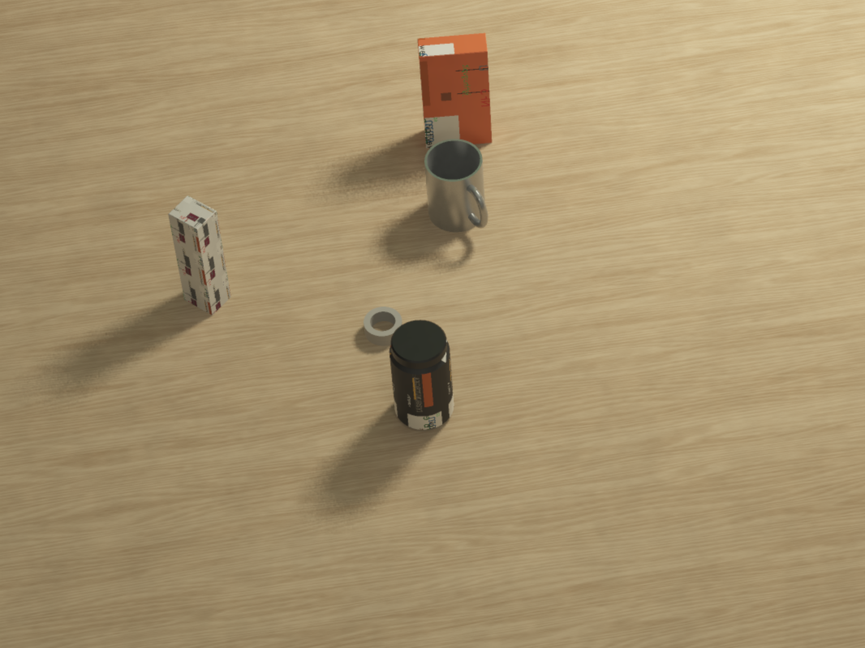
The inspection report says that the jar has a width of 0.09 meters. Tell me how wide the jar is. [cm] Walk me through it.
Actual span = 9.0 cm (your figure)
Answer: 9.0 cm
